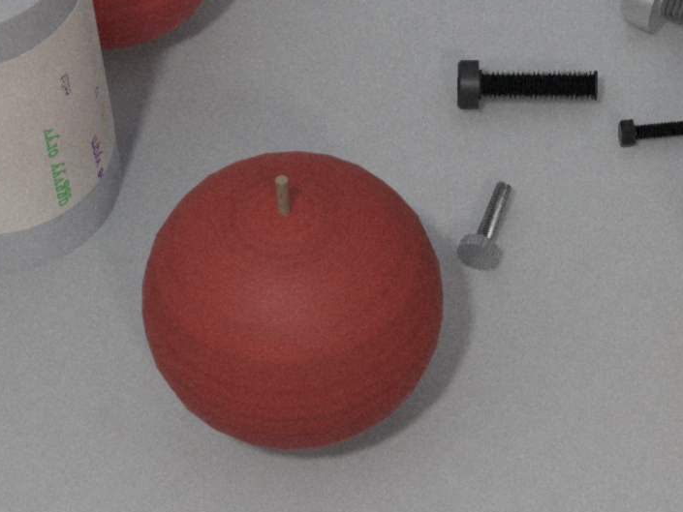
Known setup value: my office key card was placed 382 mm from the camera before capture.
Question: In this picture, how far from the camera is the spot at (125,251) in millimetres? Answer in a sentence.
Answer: The depth is 552 mm.

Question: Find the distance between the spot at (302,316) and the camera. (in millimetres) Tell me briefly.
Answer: About 470 mm.

